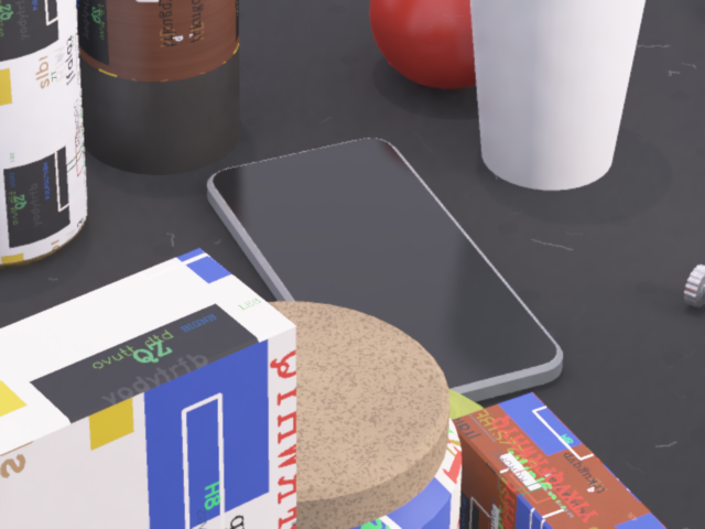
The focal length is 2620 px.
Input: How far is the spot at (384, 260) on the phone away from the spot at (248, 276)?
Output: 4.8 cm
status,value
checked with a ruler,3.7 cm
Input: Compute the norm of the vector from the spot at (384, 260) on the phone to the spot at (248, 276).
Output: 3.7 cm
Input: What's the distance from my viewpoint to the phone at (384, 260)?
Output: 69.6 cm
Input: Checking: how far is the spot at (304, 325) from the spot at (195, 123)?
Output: 21.1 cm
